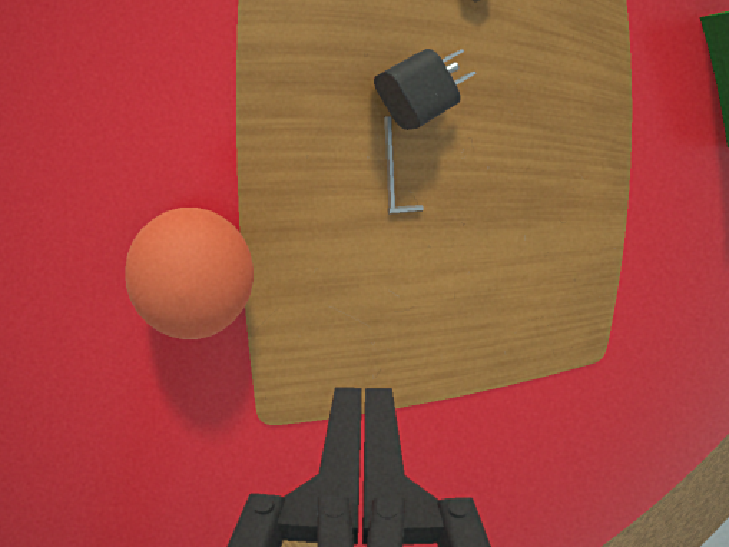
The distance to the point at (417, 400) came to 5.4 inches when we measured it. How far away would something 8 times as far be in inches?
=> 43.2 inches.
